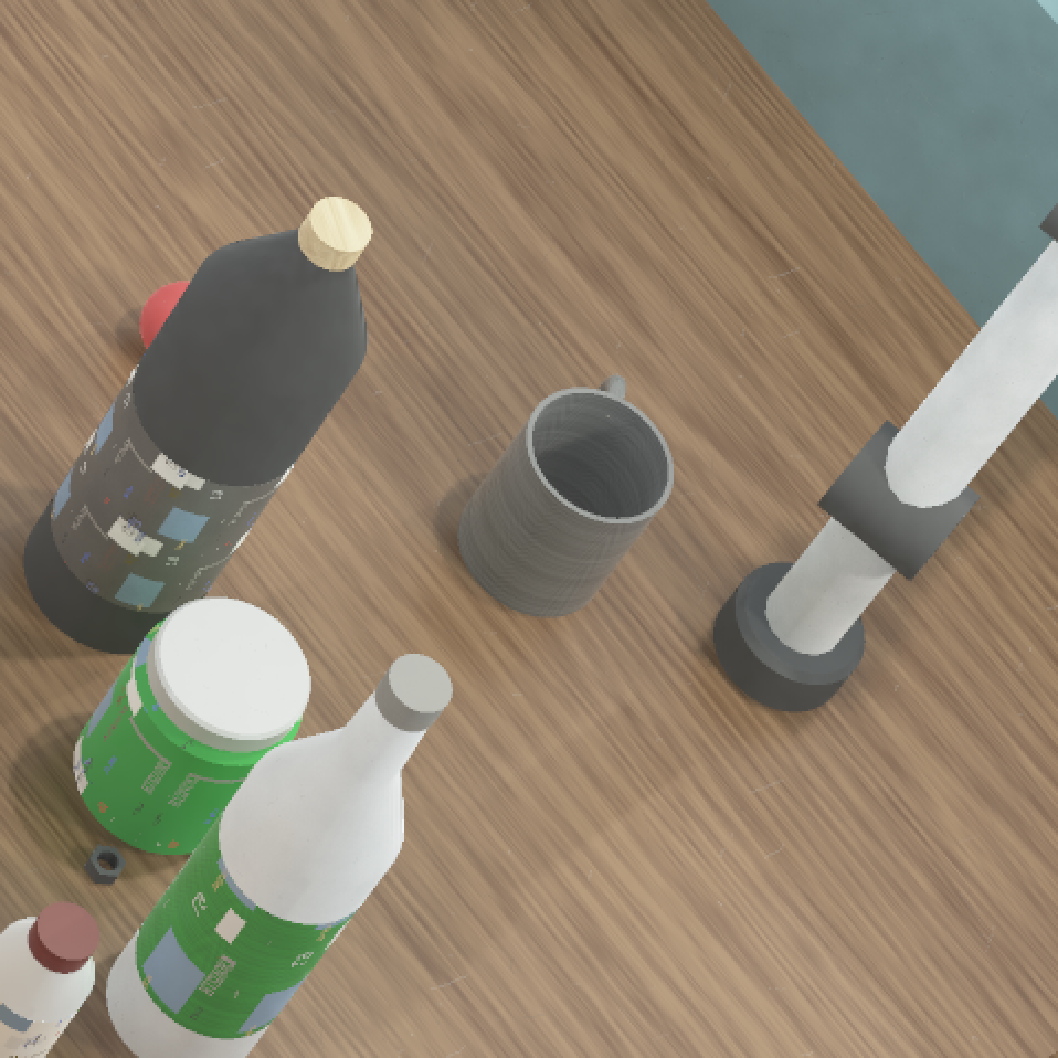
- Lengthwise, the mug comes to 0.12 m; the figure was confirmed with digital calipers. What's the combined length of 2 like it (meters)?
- 0.24 m
